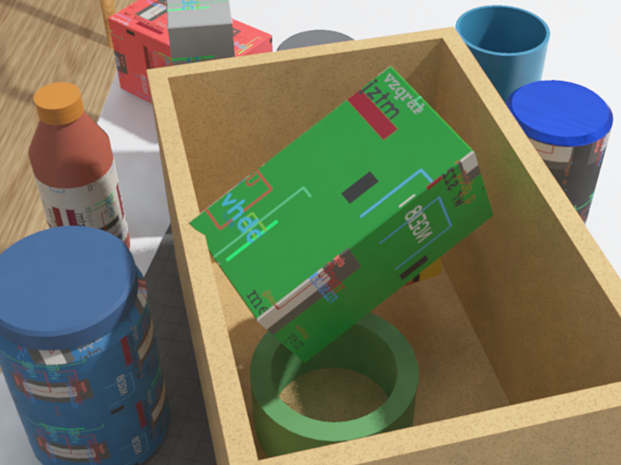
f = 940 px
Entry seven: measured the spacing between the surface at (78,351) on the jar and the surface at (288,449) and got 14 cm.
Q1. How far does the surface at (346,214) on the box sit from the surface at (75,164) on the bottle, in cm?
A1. 24.7 centimetres

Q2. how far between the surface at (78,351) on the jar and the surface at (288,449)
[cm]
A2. 14 centimetres

